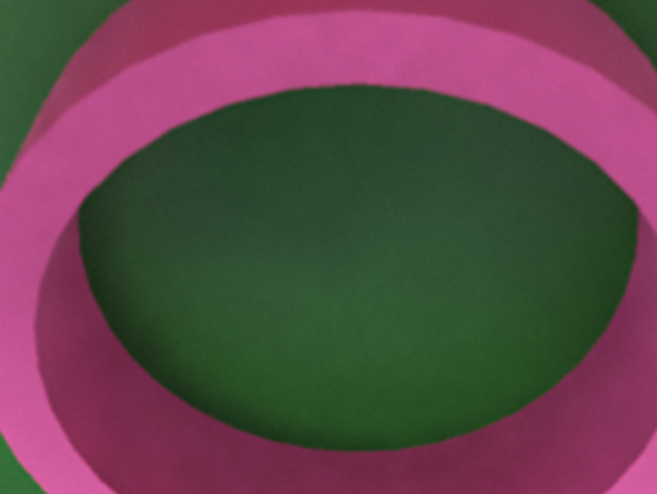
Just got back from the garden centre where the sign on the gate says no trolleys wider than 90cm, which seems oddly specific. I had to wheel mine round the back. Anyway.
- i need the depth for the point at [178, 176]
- 14.3cm.
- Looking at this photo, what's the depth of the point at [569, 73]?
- Approximately 10.7cm.
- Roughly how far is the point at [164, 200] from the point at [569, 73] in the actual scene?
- I'd say 6cm.
